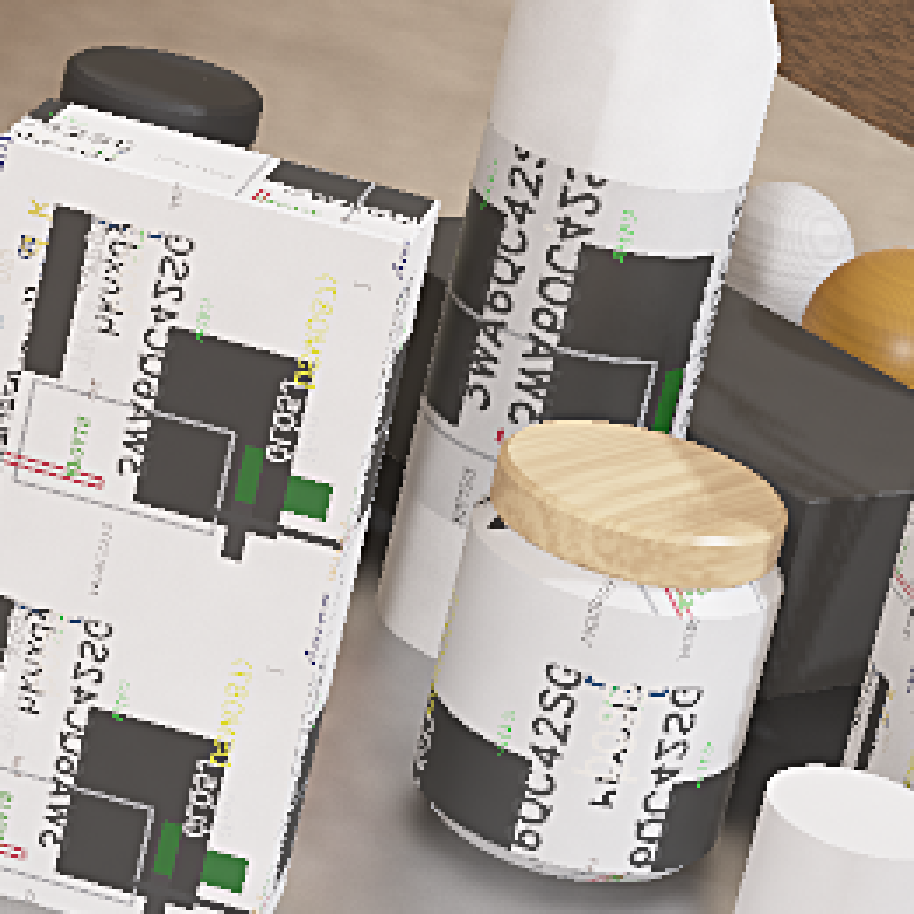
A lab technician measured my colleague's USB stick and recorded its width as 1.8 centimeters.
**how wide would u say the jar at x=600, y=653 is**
8 centimeters.

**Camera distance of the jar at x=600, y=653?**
91.8 centimeters.

